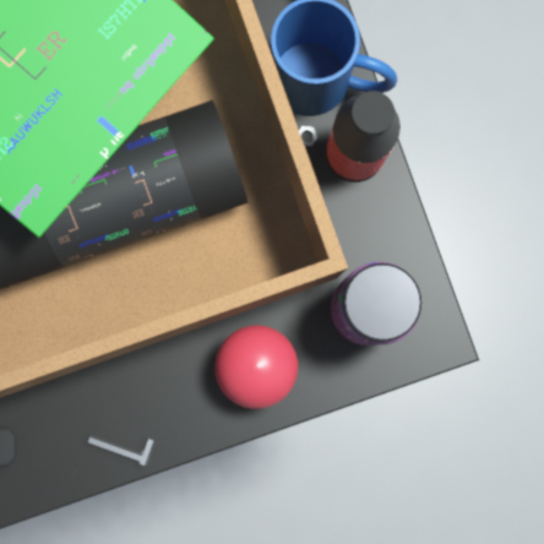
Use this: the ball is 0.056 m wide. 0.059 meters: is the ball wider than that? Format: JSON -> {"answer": false}
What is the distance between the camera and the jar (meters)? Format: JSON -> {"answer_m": 0.661}
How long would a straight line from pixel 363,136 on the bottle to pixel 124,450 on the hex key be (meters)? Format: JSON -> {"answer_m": 0.288}
